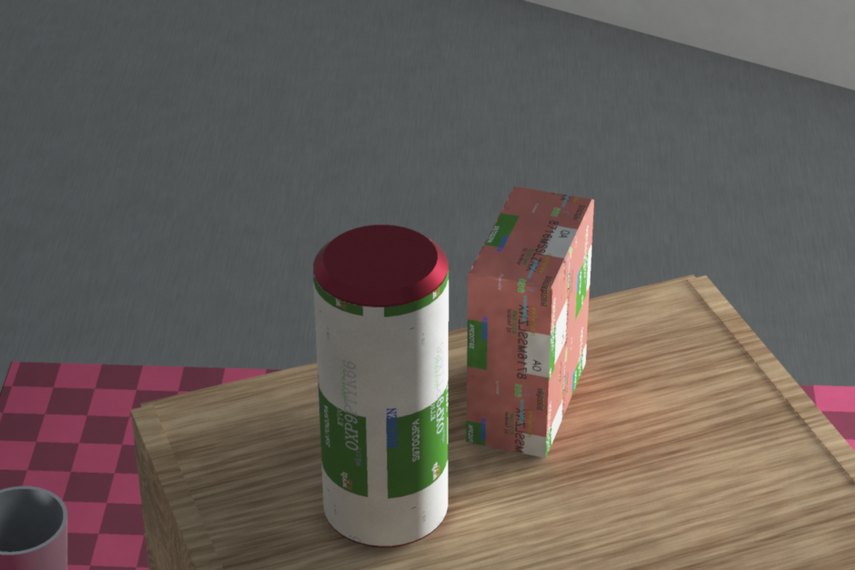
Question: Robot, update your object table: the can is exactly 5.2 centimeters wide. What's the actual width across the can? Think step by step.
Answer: True size ≈ 5.2 cm, as given
No estimate is needed, so the answer is 5.2 cm.
